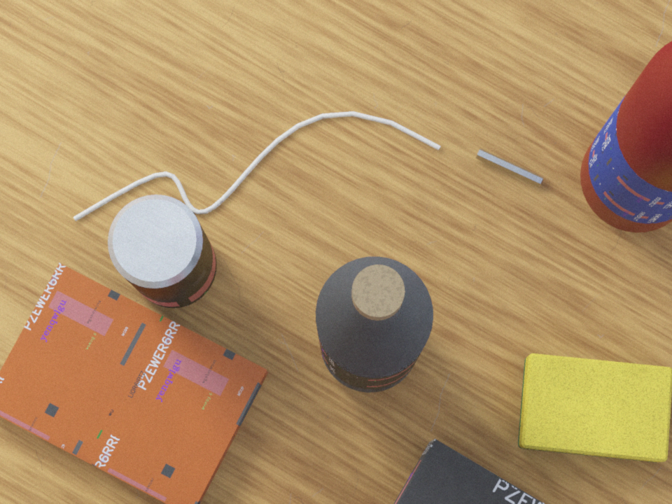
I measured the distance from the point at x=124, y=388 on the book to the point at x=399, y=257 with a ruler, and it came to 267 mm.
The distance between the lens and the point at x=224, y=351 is 1276 mm.
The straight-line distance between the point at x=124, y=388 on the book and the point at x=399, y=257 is 267 mm.
